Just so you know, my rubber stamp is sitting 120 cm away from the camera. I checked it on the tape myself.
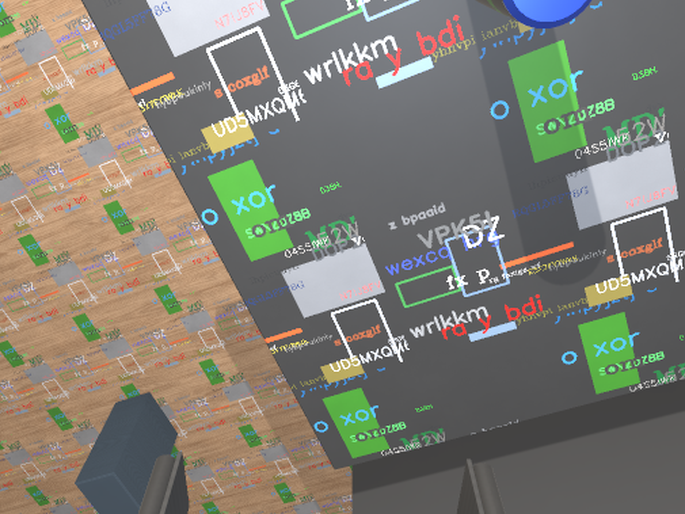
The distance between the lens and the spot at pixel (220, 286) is 147 cm.
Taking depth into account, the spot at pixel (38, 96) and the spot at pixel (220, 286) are 58 cm apart.
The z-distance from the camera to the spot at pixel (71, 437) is 172 cm.
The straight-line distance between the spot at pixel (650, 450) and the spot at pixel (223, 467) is 136 cm.
